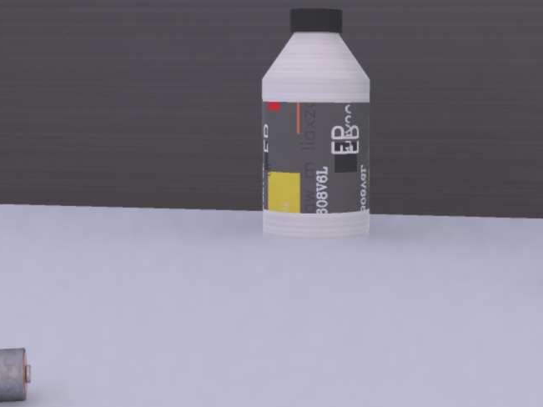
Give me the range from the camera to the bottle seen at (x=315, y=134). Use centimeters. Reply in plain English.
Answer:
63.3 centimeters, roughly.
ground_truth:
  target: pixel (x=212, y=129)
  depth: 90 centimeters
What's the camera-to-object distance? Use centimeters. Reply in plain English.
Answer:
I'll go with the given 90 centimeters.
